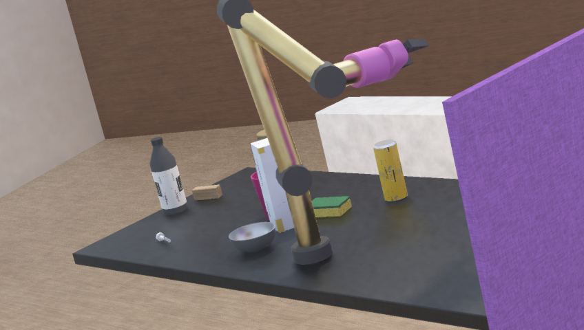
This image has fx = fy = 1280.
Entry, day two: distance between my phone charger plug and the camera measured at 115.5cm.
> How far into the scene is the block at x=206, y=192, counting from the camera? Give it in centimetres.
The block at x=206, y=192 is at a depth of 323 cm.
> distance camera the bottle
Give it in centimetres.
The distance between the lens and the bottle is 316 cm.
